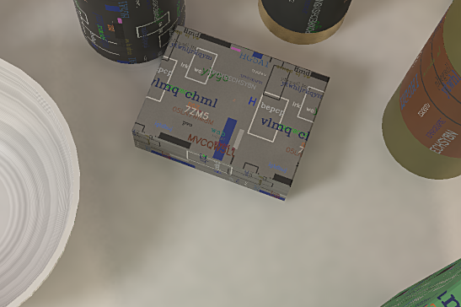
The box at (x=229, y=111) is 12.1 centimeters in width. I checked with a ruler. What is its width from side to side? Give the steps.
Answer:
Actual size: about 12.1 cm (from the question)
Answer: 12.1 cm
